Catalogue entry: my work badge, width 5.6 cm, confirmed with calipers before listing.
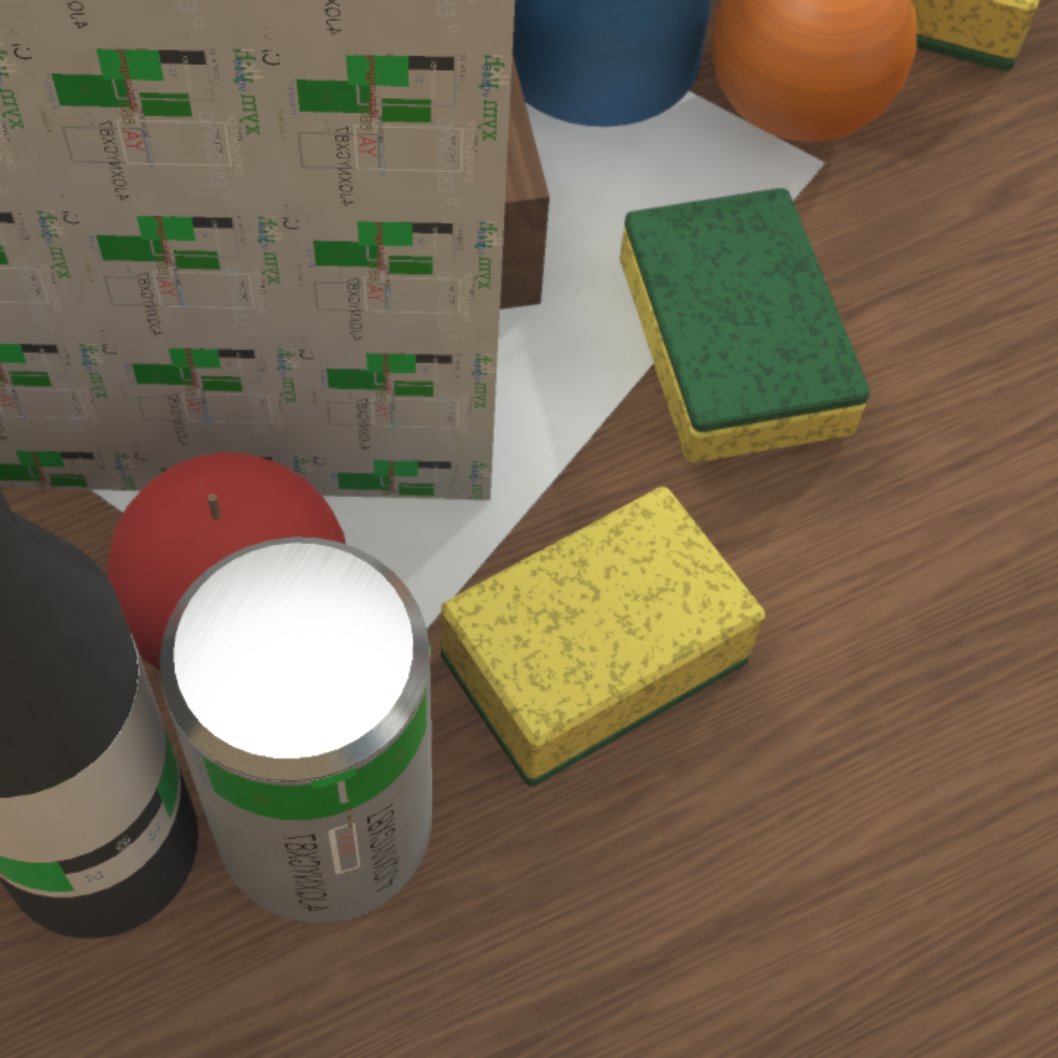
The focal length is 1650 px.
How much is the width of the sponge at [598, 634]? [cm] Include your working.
Depth ≈ 51.0 cm
Edges: (551, 545), (650, 717)
Size in the image = √((650 - 551)² + (717 - 545)²) = 198 px
Real size = depth × size in the image / focal length = 51.0 × 198 / 1650 = 6.1 cm
